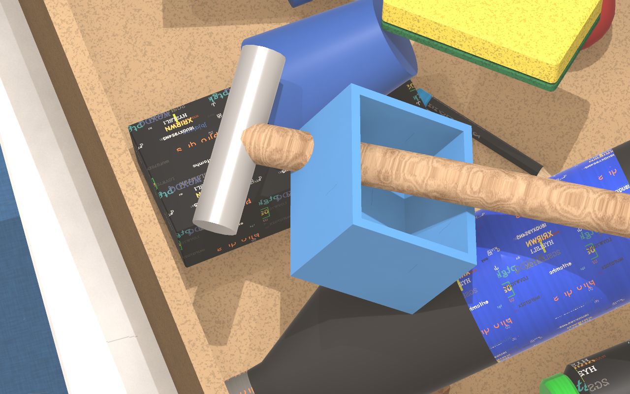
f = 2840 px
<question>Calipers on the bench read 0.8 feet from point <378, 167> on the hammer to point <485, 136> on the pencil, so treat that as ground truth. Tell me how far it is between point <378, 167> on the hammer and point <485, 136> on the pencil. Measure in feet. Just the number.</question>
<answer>0.8</answer>
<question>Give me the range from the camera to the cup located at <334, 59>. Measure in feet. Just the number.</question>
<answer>6.3</answer>
